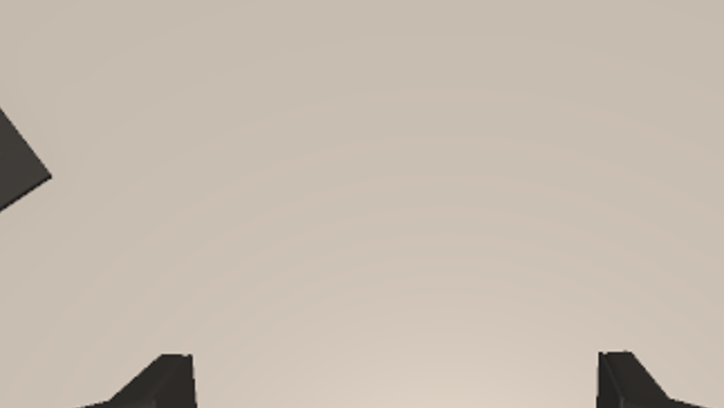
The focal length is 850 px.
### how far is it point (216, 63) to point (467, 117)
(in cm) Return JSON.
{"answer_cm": 6.2}

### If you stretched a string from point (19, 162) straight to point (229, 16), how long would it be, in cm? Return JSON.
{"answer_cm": 6}

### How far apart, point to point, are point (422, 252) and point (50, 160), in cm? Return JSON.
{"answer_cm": 8.8}

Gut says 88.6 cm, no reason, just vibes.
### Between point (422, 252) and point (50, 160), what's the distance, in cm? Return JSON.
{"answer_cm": 8.8}

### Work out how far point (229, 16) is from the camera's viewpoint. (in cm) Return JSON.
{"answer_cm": 21.5}

